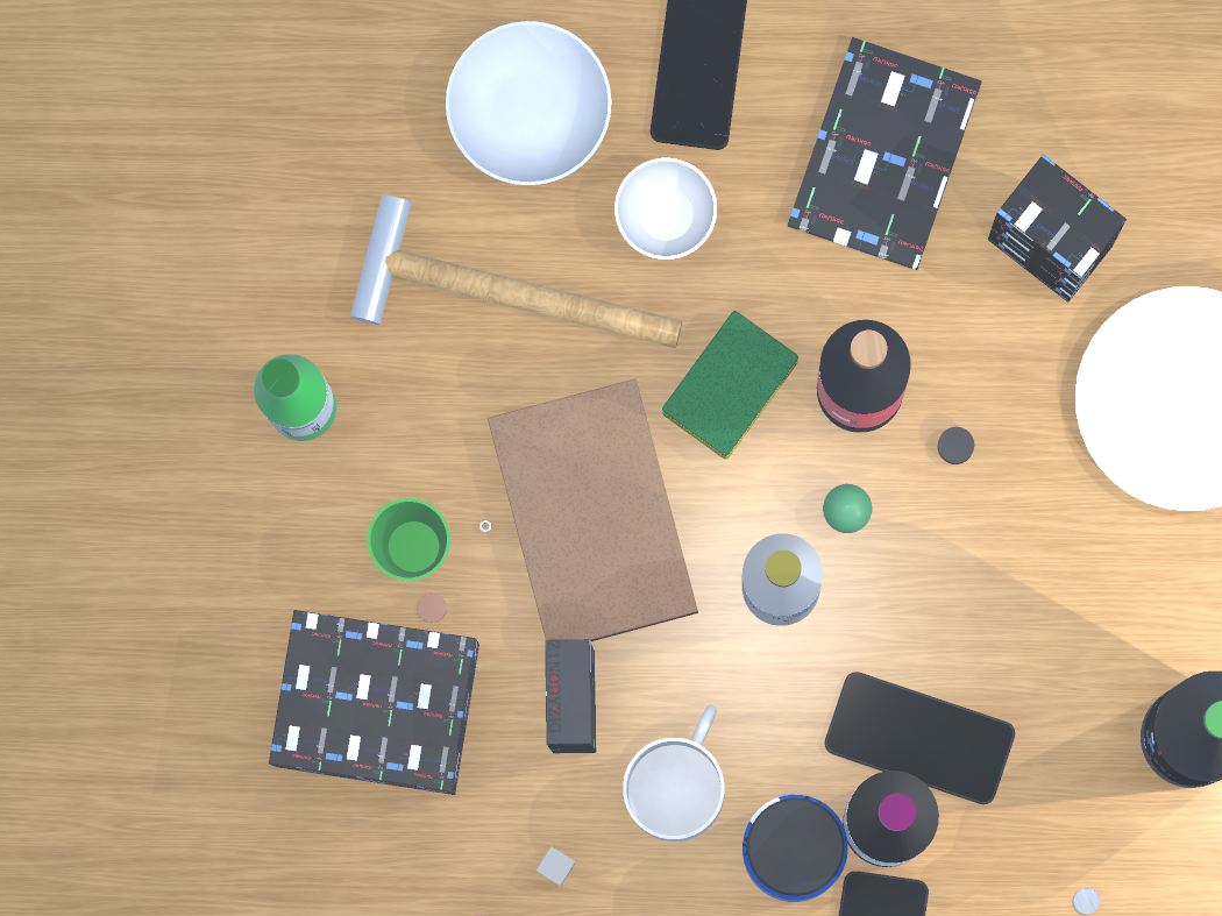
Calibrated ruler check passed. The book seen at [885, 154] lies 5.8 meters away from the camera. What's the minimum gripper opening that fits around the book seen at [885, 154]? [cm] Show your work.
Depth = 580.0 cm, as given
Opposite edges: (819, 131), (949, 175)
Size in the image = sqrt((949 - 819)^2 + (175 - 131)^2) = 137 px
Focal length: about 5330 px
Actual size = depth * size in the image / focal length = 580.0 * 137 / 5330 = 14.9 cm
